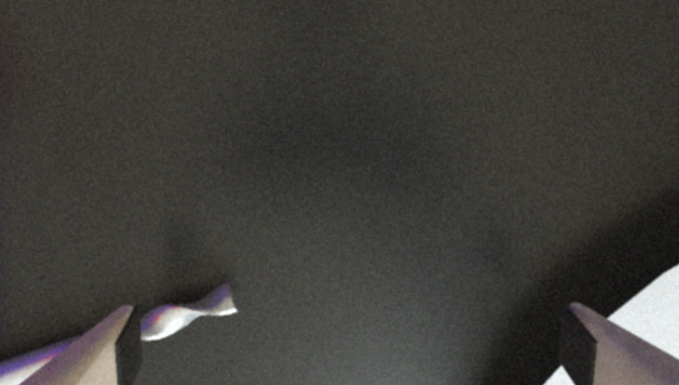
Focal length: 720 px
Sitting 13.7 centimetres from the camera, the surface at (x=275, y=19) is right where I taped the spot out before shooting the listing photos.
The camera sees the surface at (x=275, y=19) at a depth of 13.7 centimetres.
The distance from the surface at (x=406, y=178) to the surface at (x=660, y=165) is 5.1 centimetres.
